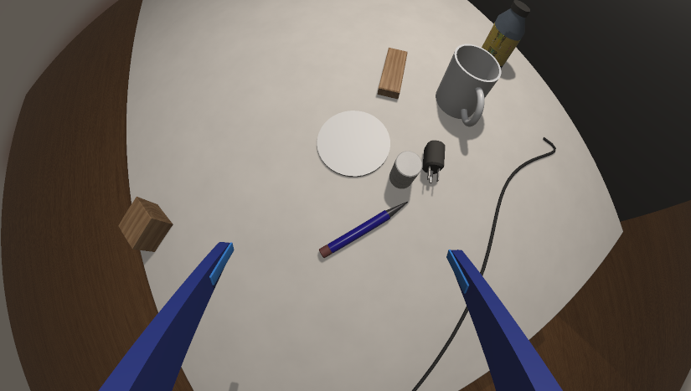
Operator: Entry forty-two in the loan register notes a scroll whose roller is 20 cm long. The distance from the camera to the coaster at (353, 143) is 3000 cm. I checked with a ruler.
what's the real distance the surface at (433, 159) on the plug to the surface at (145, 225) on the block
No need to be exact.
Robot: About 38 cm
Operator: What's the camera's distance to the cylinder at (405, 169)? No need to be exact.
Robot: About 28 cm
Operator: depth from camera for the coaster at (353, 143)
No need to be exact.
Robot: I think there's been a mix-up: it looks like 34 cm, not 3000 cm.
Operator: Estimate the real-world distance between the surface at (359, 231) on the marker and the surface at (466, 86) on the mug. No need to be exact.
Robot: About 23 cm
